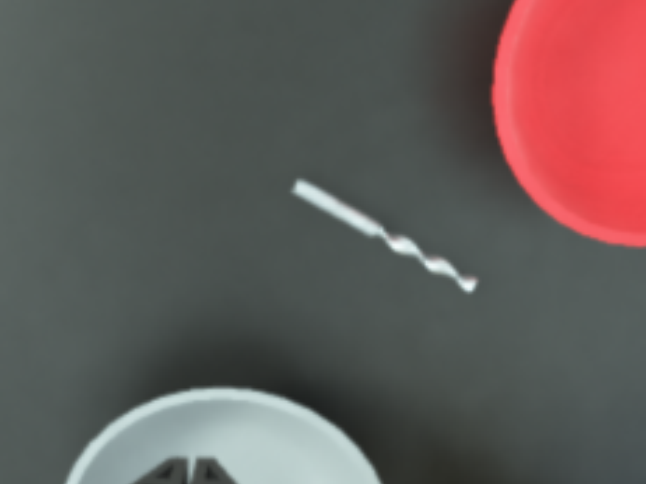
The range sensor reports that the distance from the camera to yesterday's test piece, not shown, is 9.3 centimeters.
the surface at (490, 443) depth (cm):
26.1
